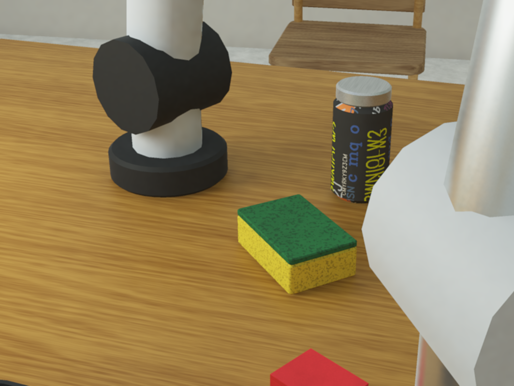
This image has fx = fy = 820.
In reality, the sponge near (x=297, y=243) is 76 millimetres wide.
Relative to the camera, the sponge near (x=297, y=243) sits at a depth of 710 millimetres.
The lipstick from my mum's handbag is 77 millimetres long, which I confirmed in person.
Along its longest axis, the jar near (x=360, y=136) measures 131 millimetres.
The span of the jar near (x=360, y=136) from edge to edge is 59 millimetres.
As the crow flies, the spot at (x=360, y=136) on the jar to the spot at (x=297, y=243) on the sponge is 159 millimetres.
